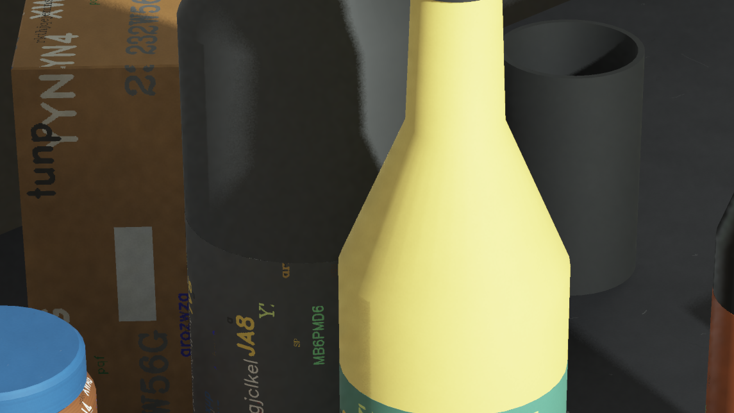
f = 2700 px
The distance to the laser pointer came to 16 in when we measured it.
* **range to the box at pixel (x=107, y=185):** 43.5 in
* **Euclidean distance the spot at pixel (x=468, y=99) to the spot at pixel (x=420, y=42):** 0.9 in
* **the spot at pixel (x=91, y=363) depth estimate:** 45 in
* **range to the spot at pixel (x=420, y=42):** 33 in
